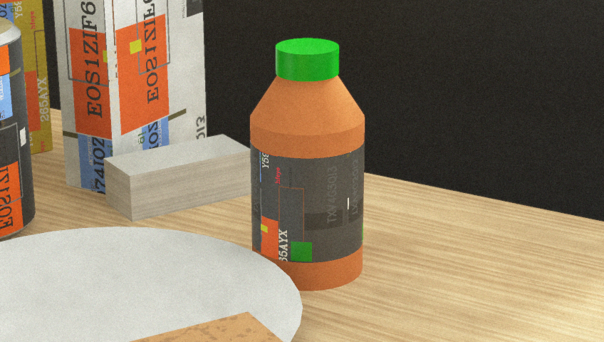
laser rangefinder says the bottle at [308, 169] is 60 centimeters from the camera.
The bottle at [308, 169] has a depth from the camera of 60 centimeters.
